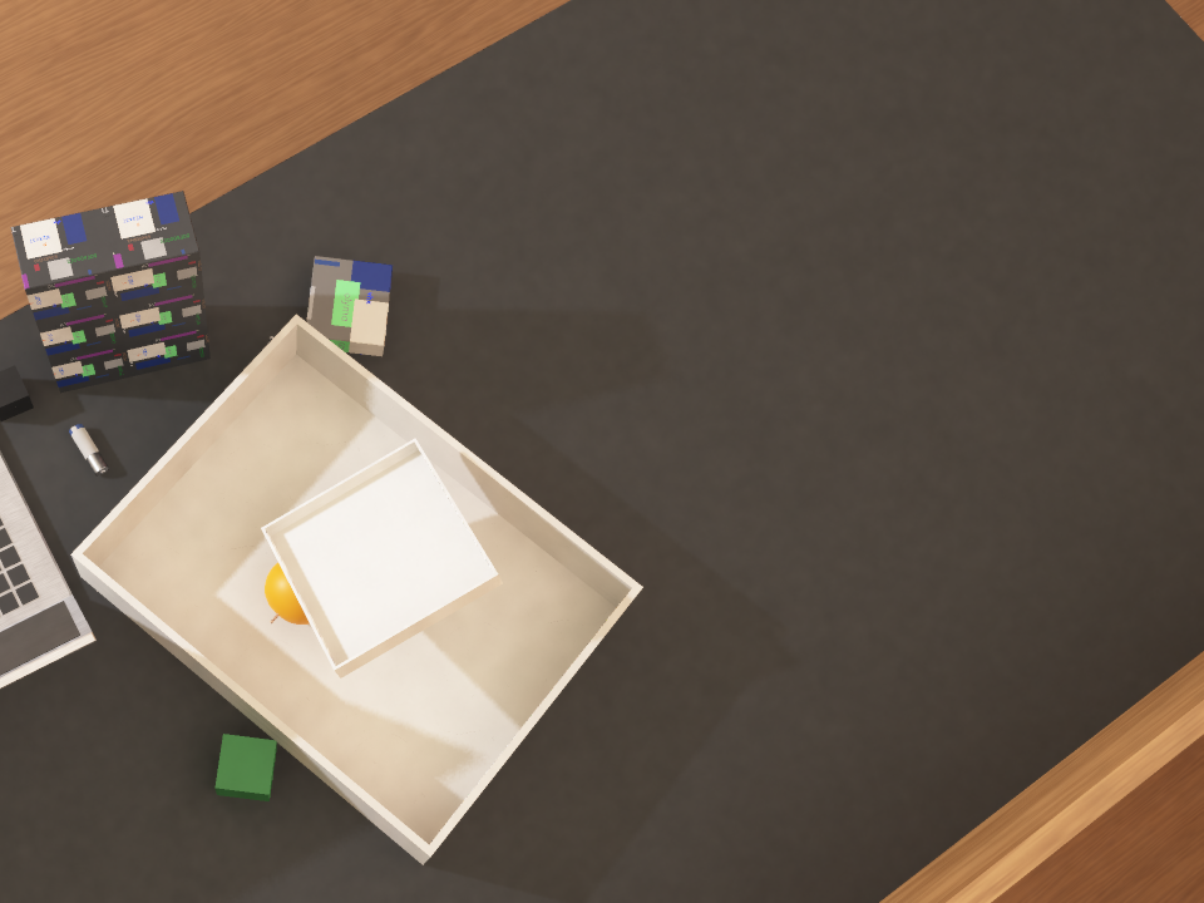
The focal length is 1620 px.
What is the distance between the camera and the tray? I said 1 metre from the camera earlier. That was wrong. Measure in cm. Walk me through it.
Real size ≈ 15.9 cm
Opposite edges: (299, 604), (458, 510)
Apparent size = √((458 - 299)² + (604 - 510)²) = 185 px
Depth = focal length · real size / apparent size = 1620 · 15.9 / 185 = 139.2 cm
